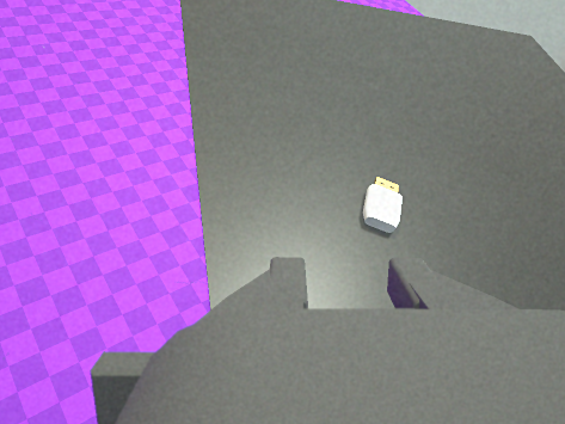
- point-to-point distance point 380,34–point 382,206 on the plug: 21 centimeters
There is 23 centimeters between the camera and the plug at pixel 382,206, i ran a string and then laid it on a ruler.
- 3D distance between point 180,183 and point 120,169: 3 centimeters
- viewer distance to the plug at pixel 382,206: 23 centimeters
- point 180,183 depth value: 22 centimeters
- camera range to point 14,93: 22 centimeters
